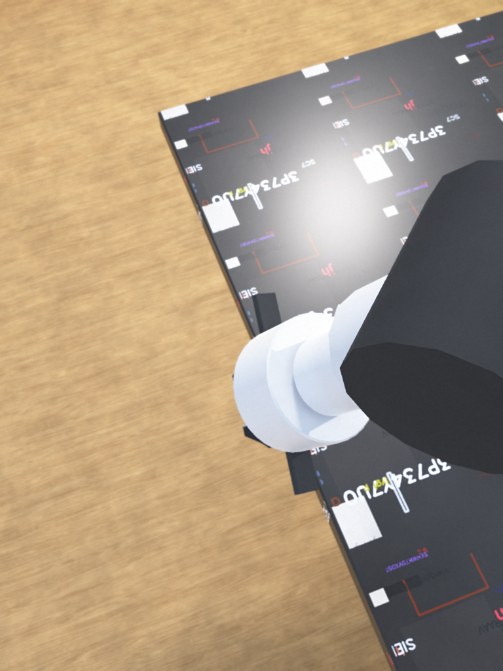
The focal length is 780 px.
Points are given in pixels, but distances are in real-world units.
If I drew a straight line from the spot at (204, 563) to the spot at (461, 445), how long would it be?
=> around 1.131 metres
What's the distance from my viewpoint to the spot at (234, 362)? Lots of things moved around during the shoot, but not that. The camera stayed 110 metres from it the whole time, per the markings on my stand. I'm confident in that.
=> Roughly 1.604 metres. The 110 metres figure must have the wrong number or unit.
